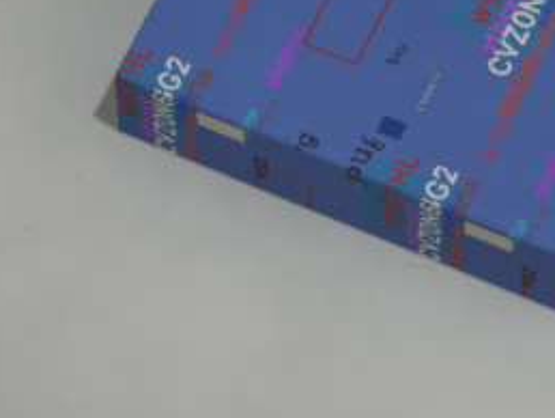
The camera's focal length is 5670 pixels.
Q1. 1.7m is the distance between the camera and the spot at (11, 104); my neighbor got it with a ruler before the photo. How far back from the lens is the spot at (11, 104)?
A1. The spot at (11, 104) is at a depth of 1.7m.

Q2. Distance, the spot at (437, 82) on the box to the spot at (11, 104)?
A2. The distance from the spot at (437, 82) on the box to the spot at (11, 104) is 0.13m.

